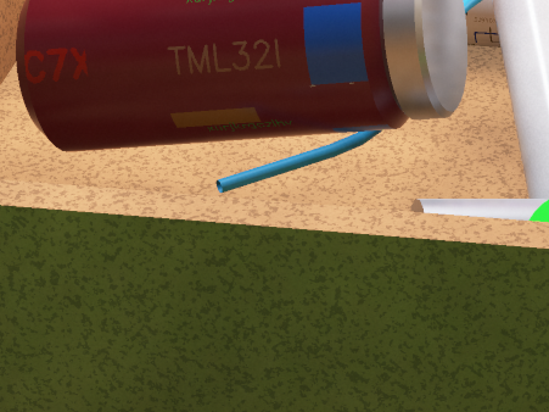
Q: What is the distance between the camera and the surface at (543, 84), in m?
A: 0.95 meters
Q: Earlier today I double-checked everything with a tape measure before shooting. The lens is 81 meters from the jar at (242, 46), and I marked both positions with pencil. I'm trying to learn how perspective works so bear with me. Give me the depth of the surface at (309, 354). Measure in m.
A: 0.772 meters
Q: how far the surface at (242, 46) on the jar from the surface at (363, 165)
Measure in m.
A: 0.112 meters
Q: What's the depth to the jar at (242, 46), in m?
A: Roughly 0.924 meters. The 81 meters figure must have the wrong number or unit.
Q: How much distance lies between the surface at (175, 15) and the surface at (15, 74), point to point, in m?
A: 0.176 meters
